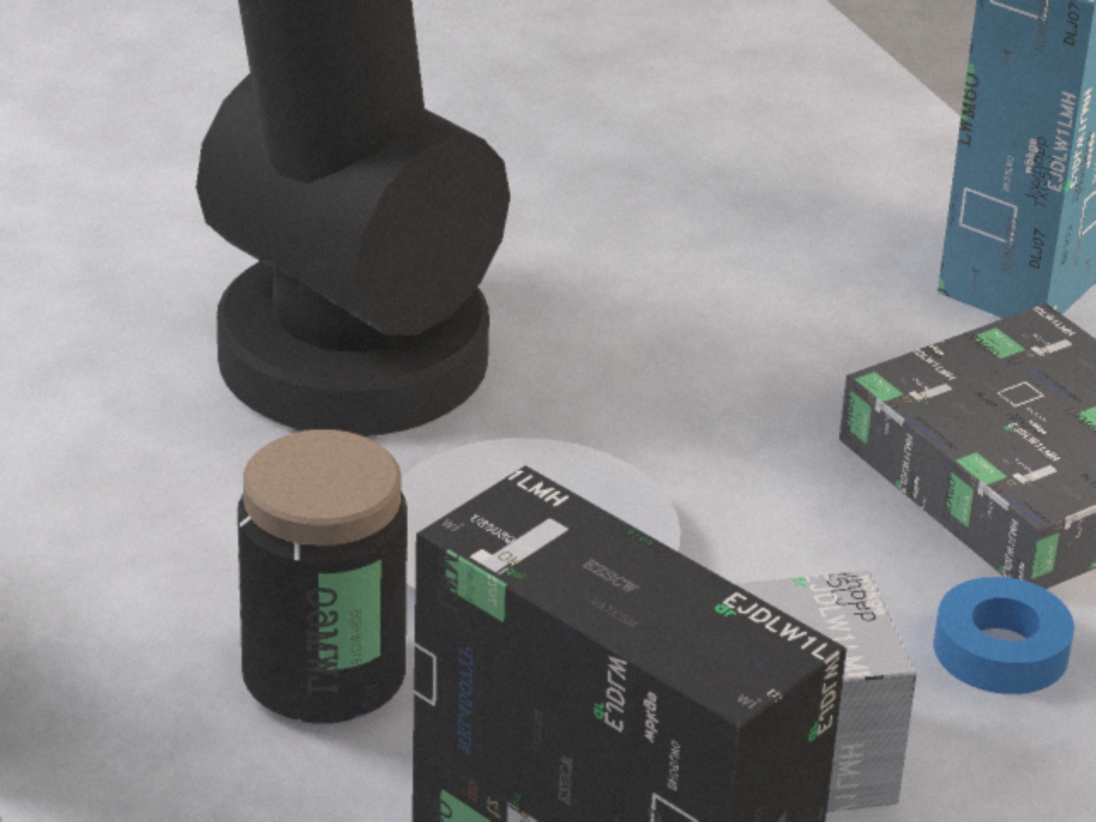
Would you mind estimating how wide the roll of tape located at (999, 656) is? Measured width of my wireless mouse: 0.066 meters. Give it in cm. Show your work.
Distance from the camera ≈ 137.9 cm
Opposite edges: (935, 624), (1071, 646)
Size in pixels = √((1071 - 935)² + (646 - 624)²) = 138 px
Focal length ≈ 2970 px
Real size = distance from the camera · size in pixels / focal length = 137.9 · 138 / 2970 = 6.4 cm
